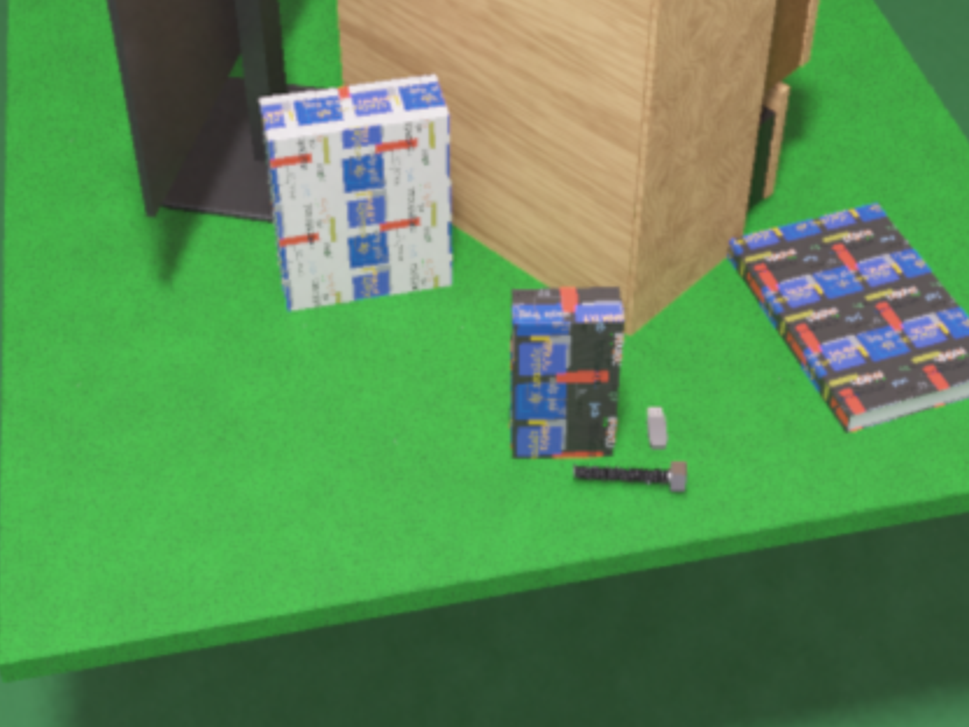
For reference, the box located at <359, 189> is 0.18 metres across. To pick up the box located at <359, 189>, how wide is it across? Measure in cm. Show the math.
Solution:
Actual span ≈ 18.0 cm, as given
Answer: 18.0 cm
